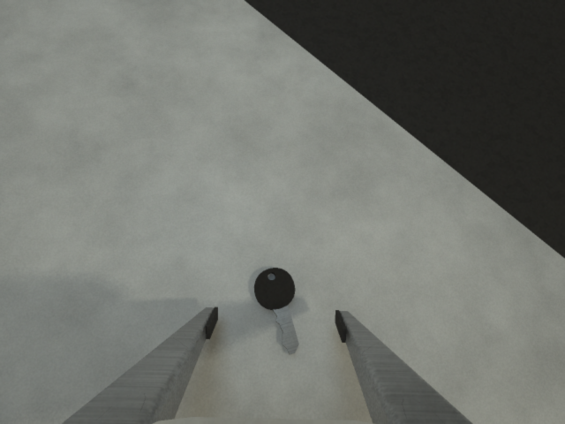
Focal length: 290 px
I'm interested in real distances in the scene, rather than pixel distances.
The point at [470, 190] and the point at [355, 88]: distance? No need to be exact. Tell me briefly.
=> roughly 4 inches
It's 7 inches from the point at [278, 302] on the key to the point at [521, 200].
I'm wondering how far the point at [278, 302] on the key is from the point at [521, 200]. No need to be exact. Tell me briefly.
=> Using the given value, 7 inches.
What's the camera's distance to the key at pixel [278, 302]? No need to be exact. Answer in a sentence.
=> The camera is 6 inches from the key at pixel [278, 302].
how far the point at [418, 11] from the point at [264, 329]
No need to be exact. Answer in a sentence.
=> I get 12 inches.
